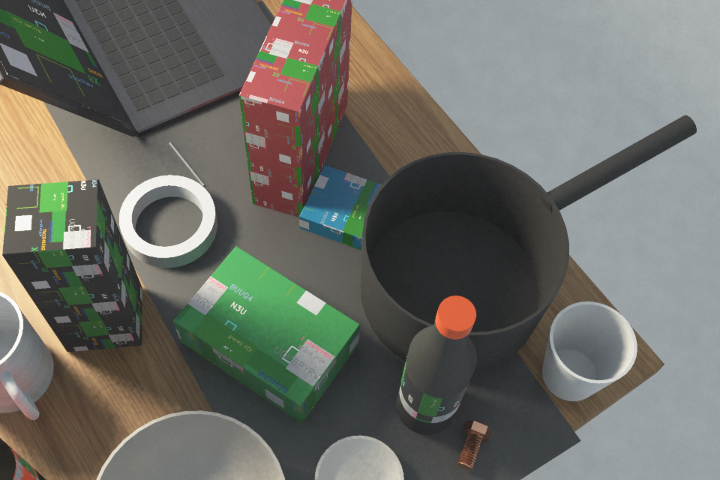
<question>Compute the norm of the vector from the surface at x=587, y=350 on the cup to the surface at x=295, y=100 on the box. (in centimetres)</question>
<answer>Roughly 39.2 cm</answer>
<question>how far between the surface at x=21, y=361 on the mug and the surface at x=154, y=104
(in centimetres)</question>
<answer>Roughly 36 cm</answer>
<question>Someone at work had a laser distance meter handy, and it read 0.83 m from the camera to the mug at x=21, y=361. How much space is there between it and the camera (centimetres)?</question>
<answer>83 cm</answer>
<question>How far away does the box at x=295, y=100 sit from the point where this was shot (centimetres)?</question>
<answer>Roughly 83.8 cm</answer>
